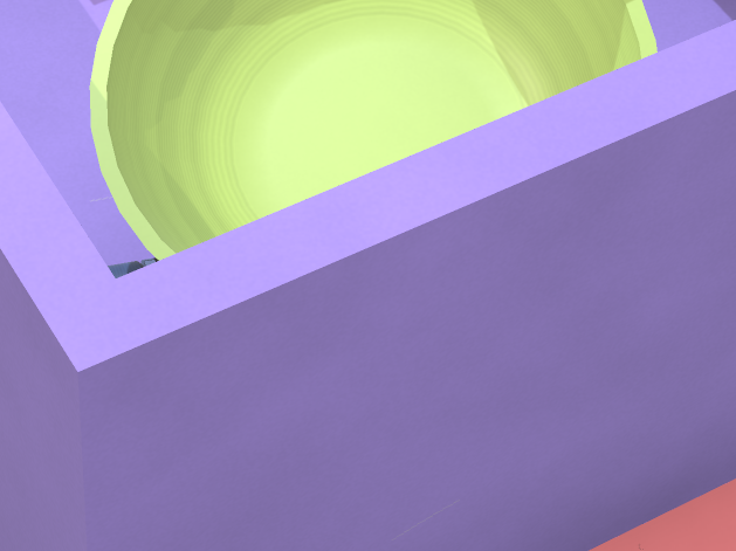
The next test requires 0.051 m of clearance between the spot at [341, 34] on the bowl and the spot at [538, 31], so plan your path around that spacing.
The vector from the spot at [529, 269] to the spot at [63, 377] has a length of 0.075 m.
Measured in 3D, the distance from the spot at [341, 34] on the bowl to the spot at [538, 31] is 0.037 m.
